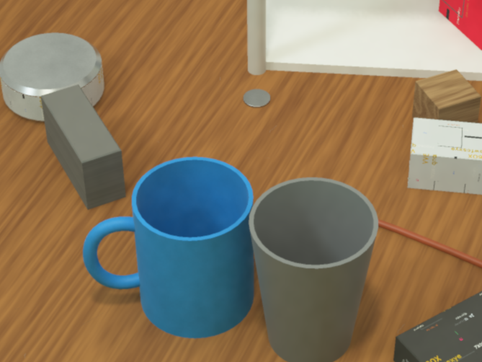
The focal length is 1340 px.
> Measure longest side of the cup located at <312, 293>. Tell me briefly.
Roughly 12.8 cm at its longest.
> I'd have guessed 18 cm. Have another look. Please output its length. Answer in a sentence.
It's about 12.8 cm long.
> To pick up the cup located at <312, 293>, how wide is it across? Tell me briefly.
Just about 7.4 cm.
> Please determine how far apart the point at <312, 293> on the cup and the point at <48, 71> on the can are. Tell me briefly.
About 36.4 cm.
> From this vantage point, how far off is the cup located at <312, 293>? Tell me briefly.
About 86.3 cm.
